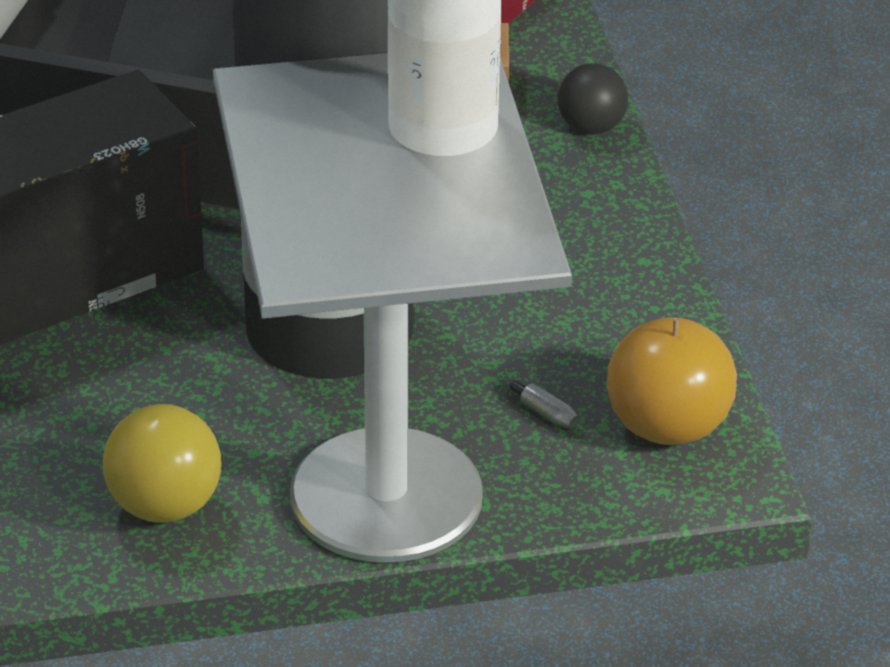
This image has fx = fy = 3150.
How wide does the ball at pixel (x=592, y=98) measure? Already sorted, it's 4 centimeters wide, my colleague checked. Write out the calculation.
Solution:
True size ~ 4.0 cm (given)
So the width is 4.0 cm.
